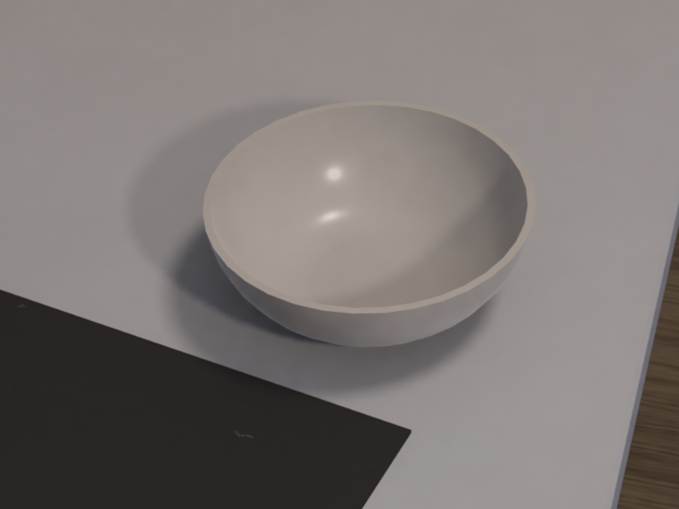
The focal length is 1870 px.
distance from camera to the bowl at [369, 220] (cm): 75.9
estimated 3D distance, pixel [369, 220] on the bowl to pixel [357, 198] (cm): 1.1
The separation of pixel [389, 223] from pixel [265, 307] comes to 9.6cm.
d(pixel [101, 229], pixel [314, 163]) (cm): 9.3
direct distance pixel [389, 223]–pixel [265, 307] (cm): 9.6
